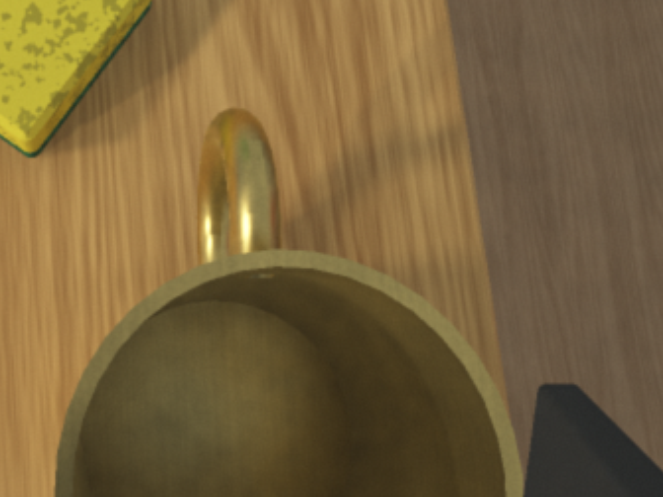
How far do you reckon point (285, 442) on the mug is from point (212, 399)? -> 23 millimeters
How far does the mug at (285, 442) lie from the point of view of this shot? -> 257 millimeters
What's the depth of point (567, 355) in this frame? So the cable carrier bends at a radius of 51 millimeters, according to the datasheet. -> 1119 millimeters
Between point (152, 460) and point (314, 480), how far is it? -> 44 millimeters
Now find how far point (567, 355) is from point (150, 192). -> 920 millimeters
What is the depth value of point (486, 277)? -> 282 millimeters
